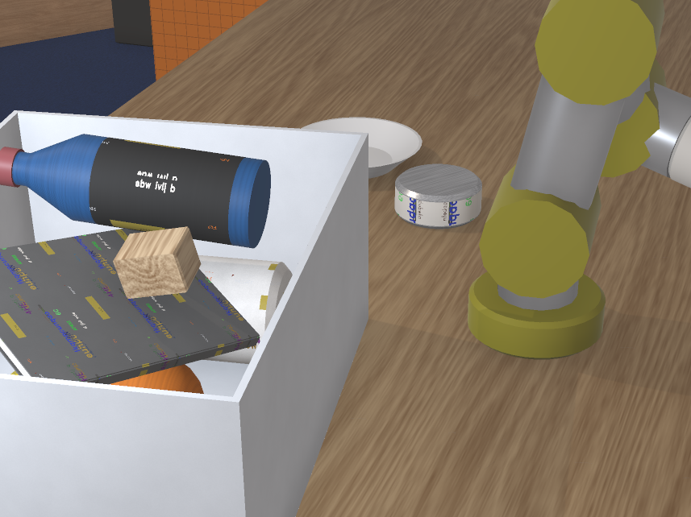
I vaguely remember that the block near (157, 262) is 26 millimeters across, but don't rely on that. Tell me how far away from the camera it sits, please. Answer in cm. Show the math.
True size ≈ 6.0 cm
Endpoints: (115, 268), (198, 258)
Size in pixels = √((198 − 115)² + (268 − 258)²) = 84 px
Focal length ≈ 1390 px
Depth = focal length × true size ÷ size in pixels = 1390 × 6.0 ÷ 84 = 99.3 cm
